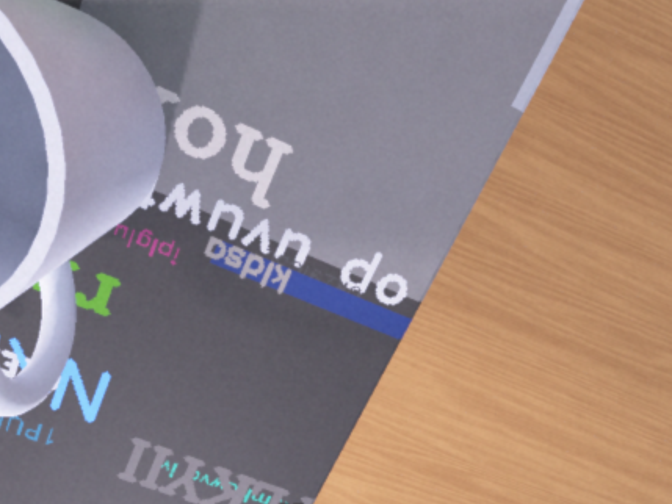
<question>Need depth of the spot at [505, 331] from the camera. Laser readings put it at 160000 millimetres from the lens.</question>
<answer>I think there's been a mix-up: it looks like 990 millimetres, not 160000 millimetres.</answer>
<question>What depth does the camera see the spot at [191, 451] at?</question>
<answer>218 millimetres.</answer>
